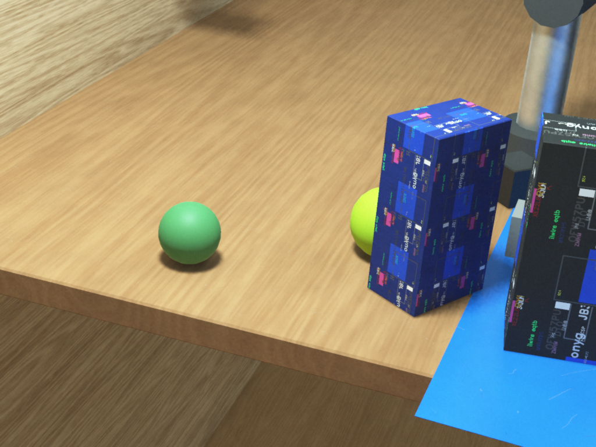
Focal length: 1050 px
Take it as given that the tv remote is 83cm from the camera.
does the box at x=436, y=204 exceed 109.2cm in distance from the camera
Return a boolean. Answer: False
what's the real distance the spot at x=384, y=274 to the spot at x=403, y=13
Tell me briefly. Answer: roughly 97.2cm
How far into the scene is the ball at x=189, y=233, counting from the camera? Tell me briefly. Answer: Maybe 93.8cm.
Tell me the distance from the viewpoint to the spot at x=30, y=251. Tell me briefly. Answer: I'd estimate 97.3cm.
